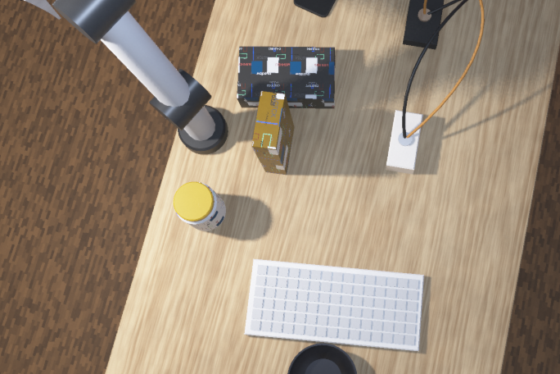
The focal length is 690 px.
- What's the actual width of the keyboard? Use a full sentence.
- In reality, the keyboard is 128 mm wide.
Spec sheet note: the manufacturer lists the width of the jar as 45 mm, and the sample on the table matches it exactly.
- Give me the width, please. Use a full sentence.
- The jar has a width of 45 mm.
